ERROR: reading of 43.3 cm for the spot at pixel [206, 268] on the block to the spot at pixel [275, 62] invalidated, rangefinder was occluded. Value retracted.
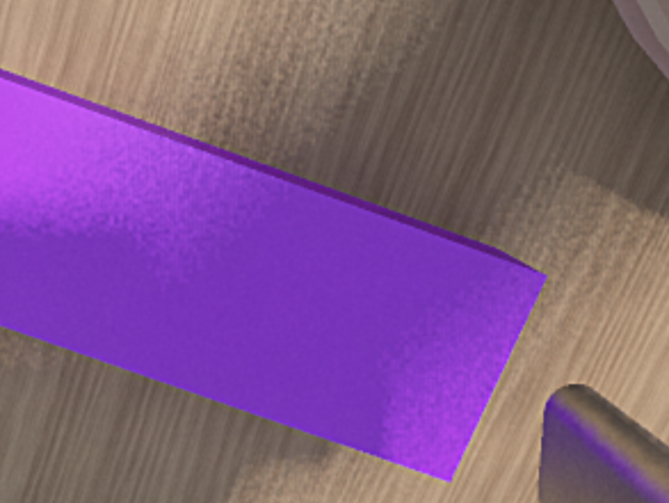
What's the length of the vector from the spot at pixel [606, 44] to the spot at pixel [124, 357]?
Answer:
14.7 cm
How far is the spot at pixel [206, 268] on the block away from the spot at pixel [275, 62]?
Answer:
6.2 cm
